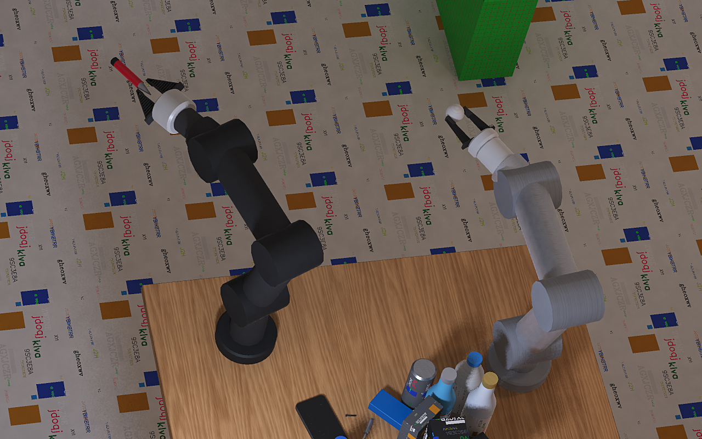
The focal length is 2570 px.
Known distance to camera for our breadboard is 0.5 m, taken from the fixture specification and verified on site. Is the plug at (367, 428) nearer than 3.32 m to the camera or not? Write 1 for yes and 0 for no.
0

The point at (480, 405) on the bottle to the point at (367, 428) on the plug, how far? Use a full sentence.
The vector from the point at (480, 405) on the bottle to the point at (367, 428) on the plug has a length of 0.25 m.

